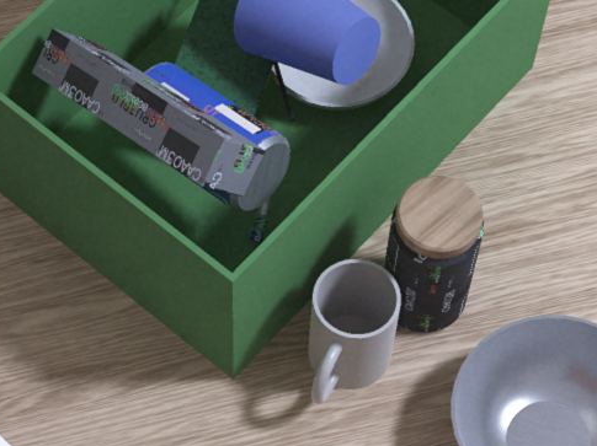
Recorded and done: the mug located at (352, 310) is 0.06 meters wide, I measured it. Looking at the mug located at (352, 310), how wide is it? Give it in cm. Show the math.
Actual size = 6.0 cm (your figure)
So the width is 6.0 cm.
